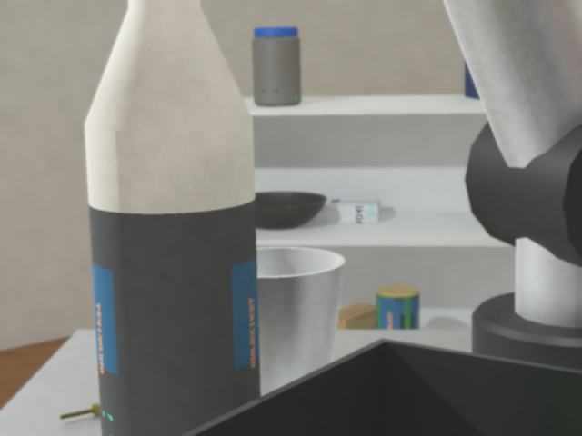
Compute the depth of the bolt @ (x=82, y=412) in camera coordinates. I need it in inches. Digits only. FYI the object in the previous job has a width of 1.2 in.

26.5

